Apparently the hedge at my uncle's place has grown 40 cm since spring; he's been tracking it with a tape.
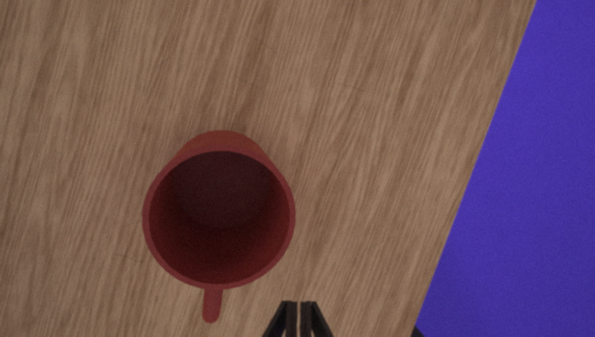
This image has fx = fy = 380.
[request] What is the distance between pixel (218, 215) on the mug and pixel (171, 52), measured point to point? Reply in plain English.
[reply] 11.4 cm
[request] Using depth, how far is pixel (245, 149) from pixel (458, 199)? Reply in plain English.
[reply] They're about 20.4 cm apart.
